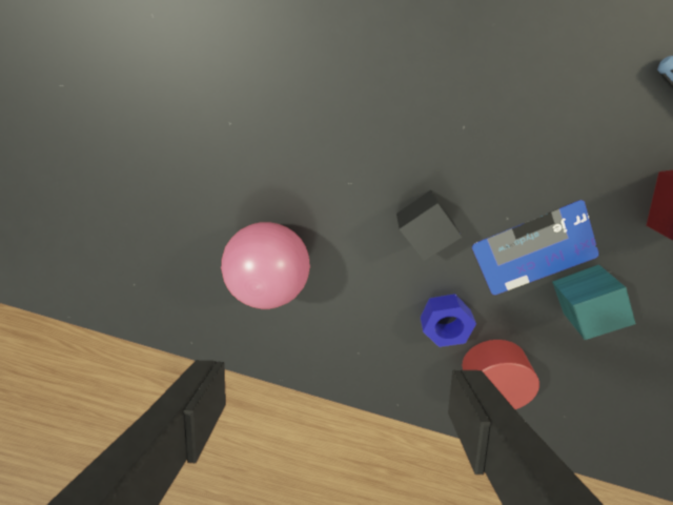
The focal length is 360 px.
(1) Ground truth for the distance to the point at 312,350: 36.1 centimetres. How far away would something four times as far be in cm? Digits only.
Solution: 144.4
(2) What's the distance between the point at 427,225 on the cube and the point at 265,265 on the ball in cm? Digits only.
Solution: 11.8
